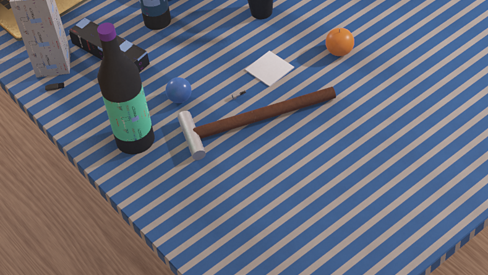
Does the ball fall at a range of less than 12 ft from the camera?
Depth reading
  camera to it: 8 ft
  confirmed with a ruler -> yes
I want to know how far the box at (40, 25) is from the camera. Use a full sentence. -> The camera sees the box at (40, 25) at a depth of 8 ft.
